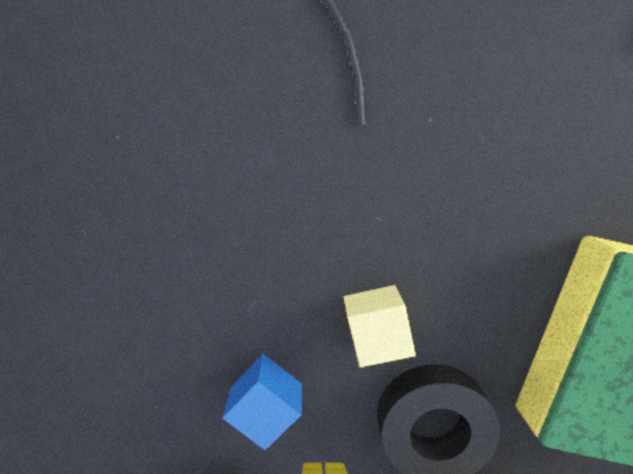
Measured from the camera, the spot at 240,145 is 0.235 m away.
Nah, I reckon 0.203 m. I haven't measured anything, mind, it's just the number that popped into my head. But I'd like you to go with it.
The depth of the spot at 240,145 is 0.235 m.
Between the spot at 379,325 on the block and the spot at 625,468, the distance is 0.182 m.
